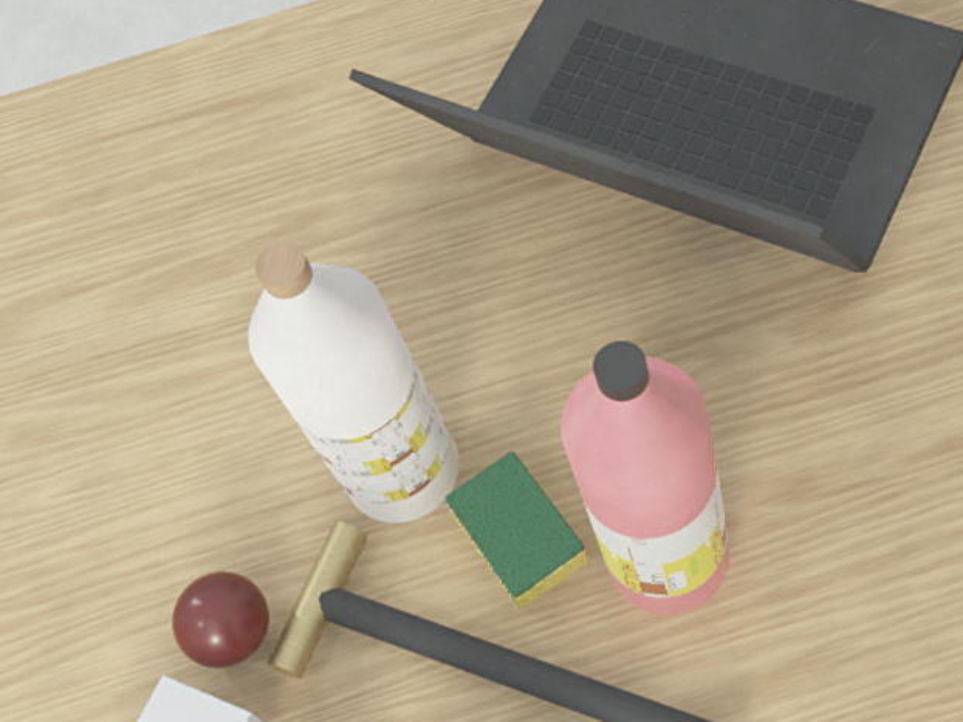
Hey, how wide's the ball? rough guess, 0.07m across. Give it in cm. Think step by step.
Distance from the camera ≈ 111.6 cm
Opposite edges: (172, 619), (268, 619)
Size in pixels = 268 - 172 = 96 px
Focal length ≈ 1610 px
Actual size = distance from the camera × size in pixels / focal length = 111.6 × 96 / 1610 = 6.7 cm
